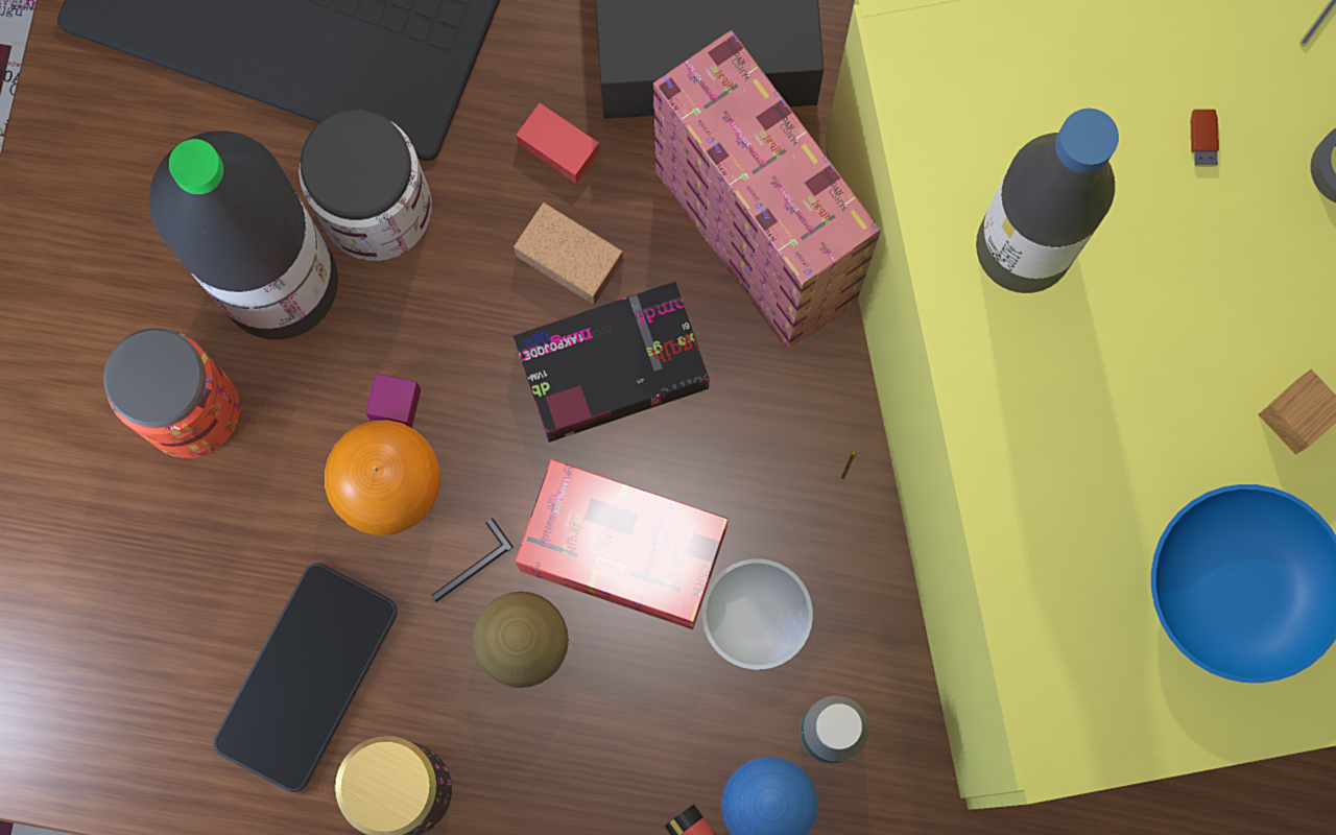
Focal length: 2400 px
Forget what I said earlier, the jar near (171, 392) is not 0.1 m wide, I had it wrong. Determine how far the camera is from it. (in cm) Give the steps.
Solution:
Real span ≈ 6.9 cm
Edges: (135, 429), (208, 356)
Span in the image = √((208 − 135)² + (429 − 356)²) = 103 px
Depth = focal length × real span / span in the image = 2400 × 6.9 / 103 = 160.8 cm
